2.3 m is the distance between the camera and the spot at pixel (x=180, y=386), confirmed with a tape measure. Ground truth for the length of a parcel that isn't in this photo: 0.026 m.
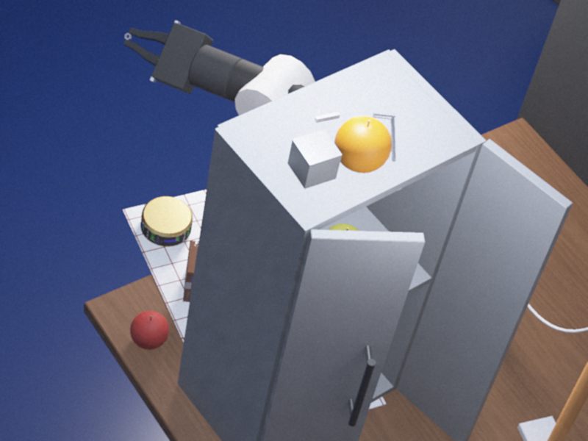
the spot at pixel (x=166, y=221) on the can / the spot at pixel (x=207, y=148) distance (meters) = 1.1
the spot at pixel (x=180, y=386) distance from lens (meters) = 2.3
